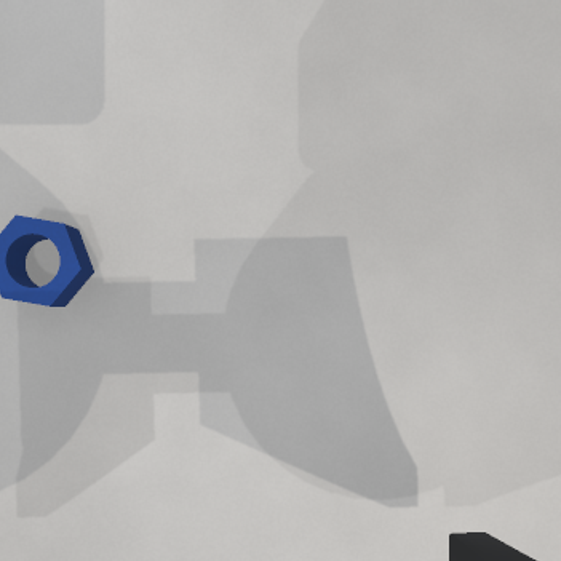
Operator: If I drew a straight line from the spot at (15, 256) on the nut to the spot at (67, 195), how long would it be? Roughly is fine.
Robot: Approximately 2 centimetres
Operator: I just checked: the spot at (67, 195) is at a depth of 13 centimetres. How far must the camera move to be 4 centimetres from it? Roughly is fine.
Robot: 9 centimetres
